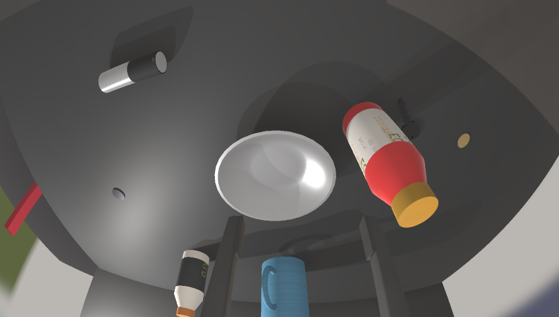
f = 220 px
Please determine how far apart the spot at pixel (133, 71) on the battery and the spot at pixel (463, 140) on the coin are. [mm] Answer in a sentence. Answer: My estimate is 376 millimeters.
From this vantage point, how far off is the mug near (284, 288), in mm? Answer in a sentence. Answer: The depth is 317 millimeters.
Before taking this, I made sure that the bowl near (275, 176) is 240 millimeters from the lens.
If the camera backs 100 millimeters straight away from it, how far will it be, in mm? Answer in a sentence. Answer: Going by the figure you gave, it's 340 millimeters.
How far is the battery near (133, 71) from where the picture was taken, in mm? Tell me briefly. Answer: 147 millimeters from the camera.
